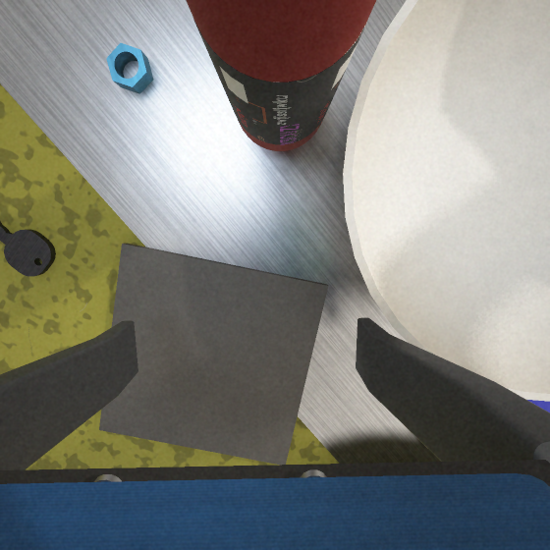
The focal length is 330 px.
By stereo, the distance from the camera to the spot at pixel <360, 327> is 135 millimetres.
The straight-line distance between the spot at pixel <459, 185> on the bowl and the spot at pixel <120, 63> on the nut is 168 millimetres.
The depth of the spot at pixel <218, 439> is 181 millimetres.
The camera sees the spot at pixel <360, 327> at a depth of 135 millimetres.
